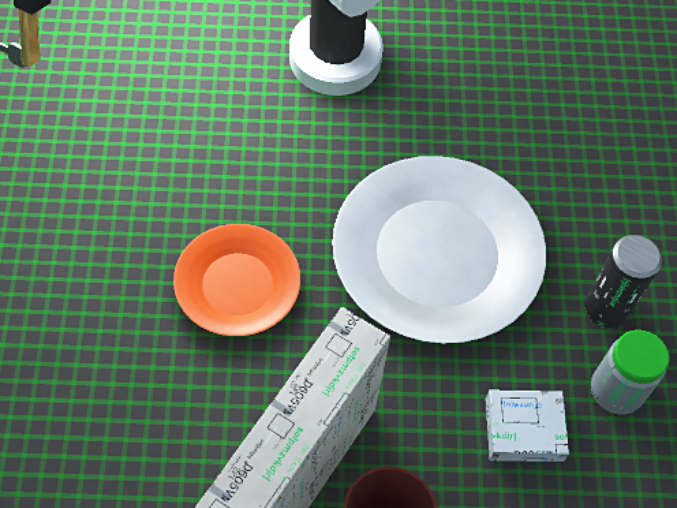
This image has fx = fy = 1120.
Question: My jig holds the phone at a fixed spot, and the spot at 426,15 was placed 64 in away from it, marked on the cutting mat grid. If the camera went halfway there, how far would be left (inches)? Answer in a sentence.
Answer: That would be 32 in.

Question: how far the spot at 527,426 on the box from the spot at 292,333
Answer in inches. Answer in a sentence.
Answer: It comes to 11.9 in.

